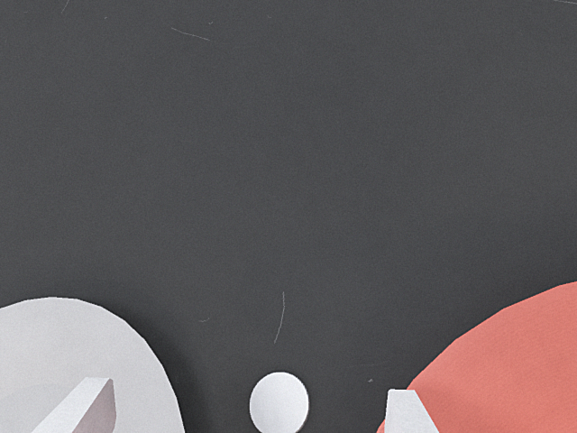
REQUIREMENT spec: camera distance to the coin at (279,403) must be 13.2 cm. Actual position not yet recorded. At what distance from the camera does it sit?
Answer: 16.9 cm
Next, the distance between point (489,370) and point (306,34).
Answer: 16.6 cm
